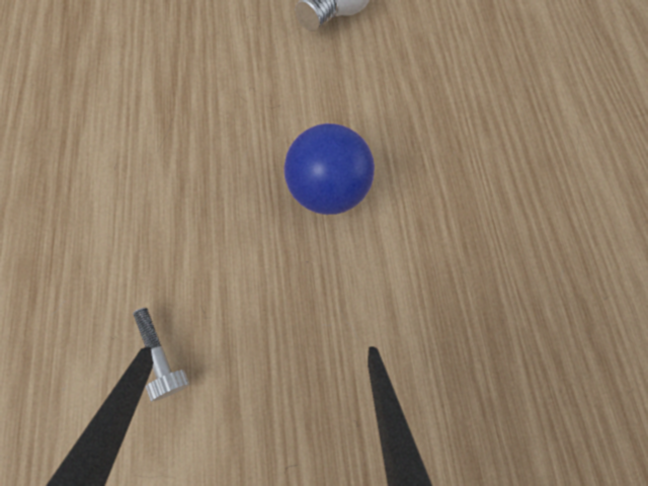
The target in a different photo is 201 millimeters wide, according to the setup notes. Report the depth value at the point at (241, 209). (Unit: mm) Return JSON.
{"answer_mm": 211}
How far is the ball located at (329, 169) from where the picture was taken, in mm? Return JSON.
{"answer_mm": 185}
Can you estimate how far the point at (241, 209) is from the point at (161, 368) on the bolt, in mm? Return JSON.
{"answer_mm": 77}
